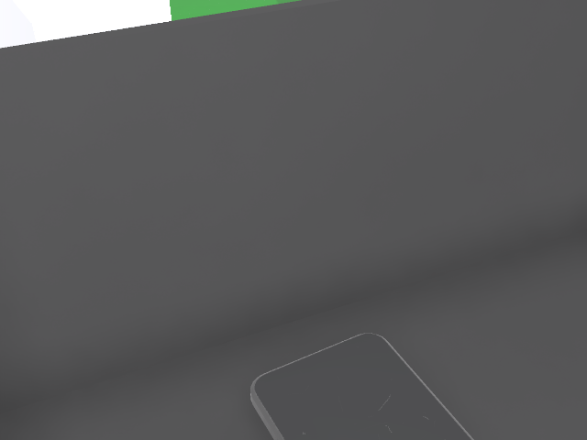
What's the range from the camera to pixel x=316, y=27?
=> 10.9 inches, roughly.
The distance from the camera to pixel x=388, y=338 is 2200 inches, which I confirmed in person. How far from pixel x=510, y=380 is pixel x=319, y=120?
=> I'd say 6.1 inches.
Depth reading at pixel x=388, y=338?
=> It looks closer to 14.1 inches, so I'd double-check that 2200 inches.
